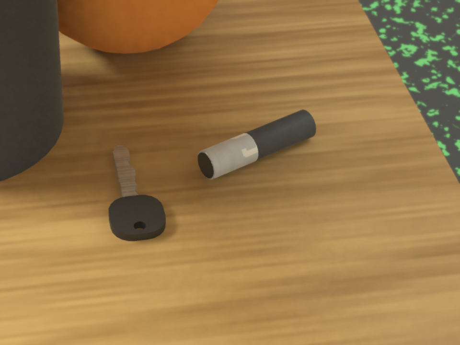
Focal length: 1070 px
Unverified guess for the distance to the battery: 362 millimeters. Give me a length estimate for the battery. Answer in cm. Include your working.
Distance from the camera ≈ 37.0 cm
Edges: (200, 167), (314, 120)
Apparent size = √((314 - 200)² + (167 - 120)²) = 123 px
Physical size = distance from the camera × apparent size / focal length = 37.0 × 123 / 1070 = 4.3 cm
